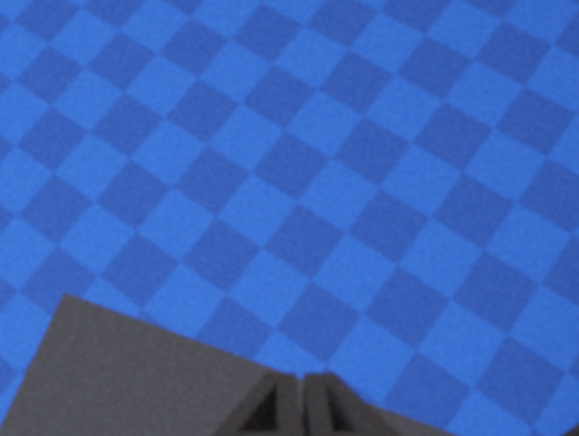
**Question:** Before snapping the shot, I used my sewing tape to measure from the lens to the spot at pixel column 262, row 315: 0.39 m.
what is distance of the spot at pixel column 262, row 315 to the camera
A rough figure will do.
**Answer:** 0.39 m

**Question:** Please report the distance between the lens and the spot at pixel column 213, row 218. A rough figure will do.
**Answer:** 0.41 m

